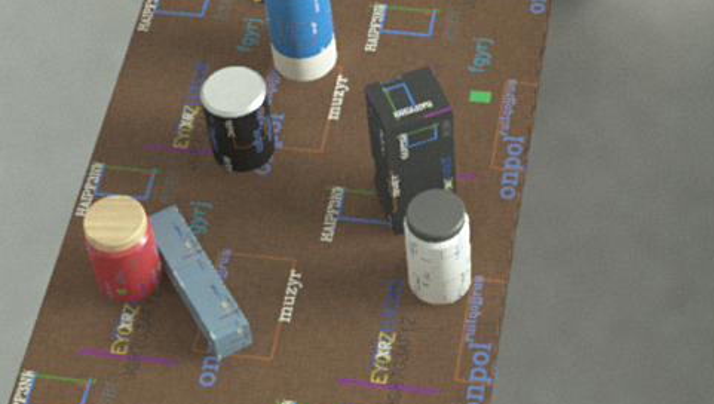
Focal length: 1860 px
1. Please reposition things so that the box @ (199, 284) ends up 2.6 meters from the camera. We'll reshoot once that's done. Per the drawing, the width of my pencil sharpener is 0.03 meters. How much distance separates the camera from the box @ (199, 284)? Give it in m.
The box @ (199, 284) sits about 2.02 meters away.
